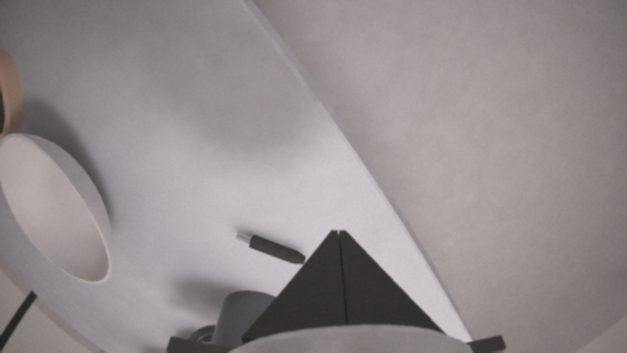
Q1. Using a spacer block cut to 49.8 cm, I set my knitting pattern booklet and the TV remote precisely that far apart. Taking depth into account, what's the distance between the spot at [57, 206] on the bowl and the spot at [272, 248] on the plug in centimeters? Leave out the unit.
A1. 23

